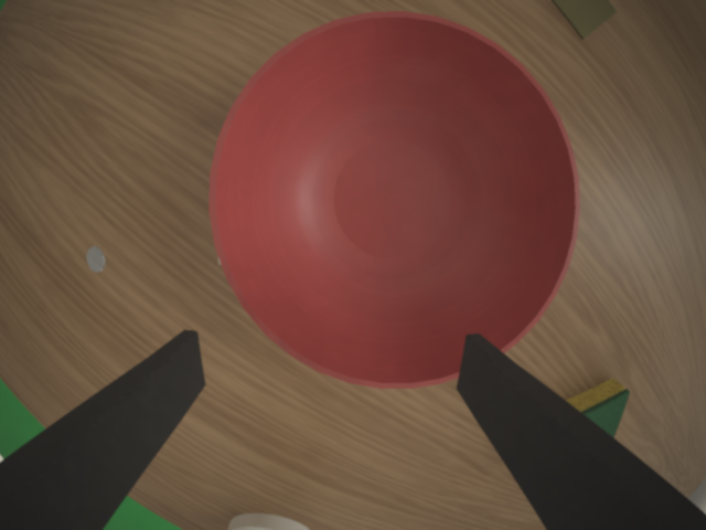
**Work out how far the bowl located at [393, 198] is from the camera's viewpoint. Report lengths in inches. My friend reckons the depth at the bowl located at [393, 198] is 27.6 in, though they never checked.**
The camera is 6.5 in from the bowl located at [393, 198].

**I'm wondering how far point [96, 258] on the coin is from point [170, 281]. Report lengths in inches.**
Estimated: 2.5 in.

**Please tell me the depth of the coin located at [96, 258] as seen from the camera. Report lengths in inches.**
Approximately 6.5 in.

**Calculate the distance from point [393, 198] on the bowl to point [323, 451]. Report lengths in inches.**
Straight line: 7.2 in.

